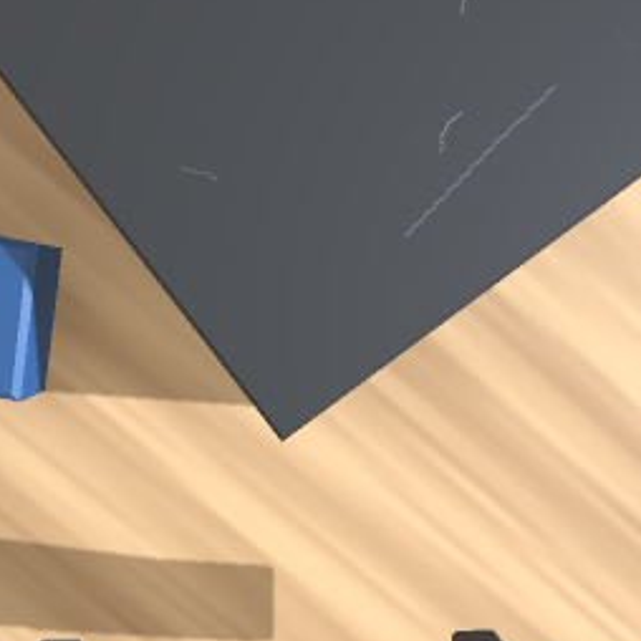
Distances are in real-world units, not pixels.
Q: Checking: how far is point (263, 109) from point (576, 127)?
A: approximately 41mm
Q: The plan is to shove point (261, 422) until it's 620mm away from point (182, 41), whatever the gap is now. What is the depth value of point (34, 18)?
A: approximately 101mm
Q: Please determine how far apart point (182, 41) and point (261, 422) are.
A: approximately 64mm
